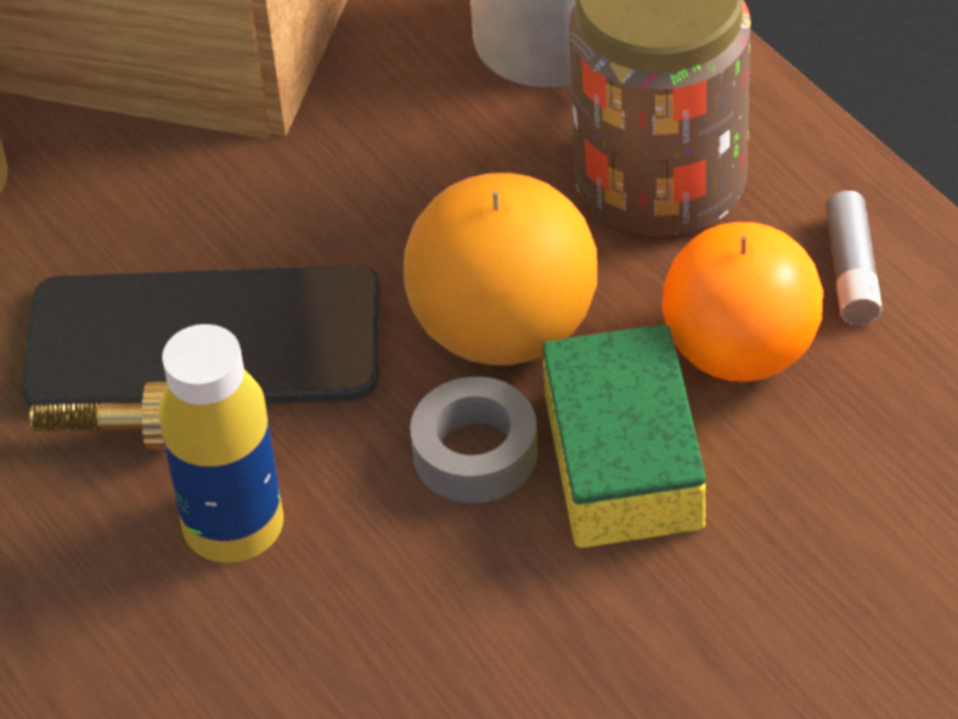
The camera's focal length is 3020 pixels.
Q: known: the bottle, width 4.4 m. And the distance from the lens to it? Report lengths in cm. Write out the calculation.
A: 4.4 m can't be right, so I'll go by the picture.
Real size ≈ 4.1 cm
Endpoints: (167, 453), (269, 433)
Apparent size = √((269 − 167)² + (453 − 433)²) = 104 px
Depth = focal length × real size ÷ apparent size = 3020 × 4.1 ÷ 104 = 119.1 cm
